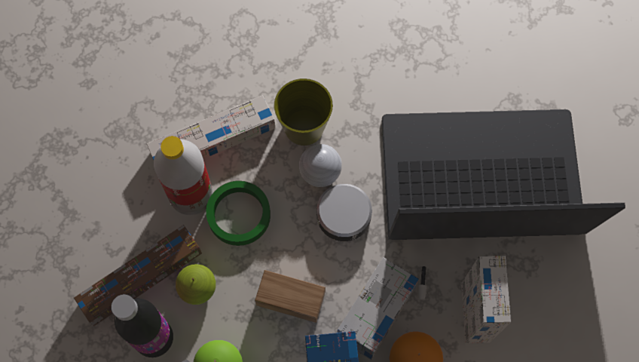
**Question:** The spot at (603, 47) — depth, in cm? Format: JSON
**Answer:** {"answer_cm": 156.6}

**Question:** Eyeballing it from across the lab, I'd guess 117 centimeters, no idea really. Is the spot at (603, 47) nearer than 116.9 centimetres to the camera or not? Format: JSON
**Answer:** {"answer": false}

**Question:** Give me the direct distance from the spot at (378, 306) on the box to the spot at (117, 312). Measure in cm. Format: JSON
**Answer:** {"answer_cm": 37.6}

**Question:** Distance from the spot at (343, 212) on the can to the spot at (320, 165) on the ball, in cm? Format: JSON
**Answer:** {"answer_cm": 8}

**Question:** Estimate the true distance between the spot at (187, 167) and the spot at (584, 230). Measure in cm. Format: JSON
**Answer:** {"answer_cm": 60.2}

